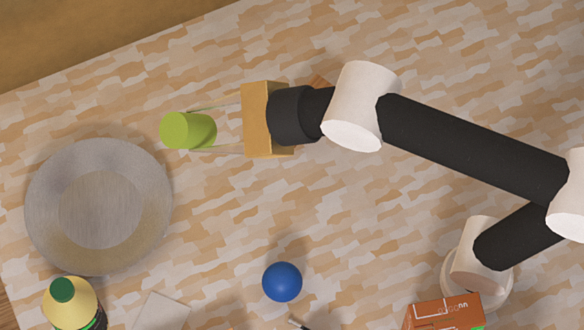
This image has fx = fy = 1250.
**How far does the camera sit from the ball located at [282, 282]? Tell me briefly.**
Around 1.7 m.

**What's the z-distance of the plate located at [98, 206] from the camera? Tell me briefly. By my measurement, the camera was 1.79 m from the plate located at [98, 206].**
Using the given value, 1.79 m.

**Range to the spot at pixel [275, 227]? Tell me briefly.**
That's 1.78 m.

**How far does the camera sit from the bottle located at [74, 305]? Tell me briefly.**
The depth is 1.58 m.

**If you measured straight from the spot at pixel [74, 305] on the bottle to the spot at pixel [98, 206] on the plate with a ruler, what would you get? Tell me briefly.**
0.24 m

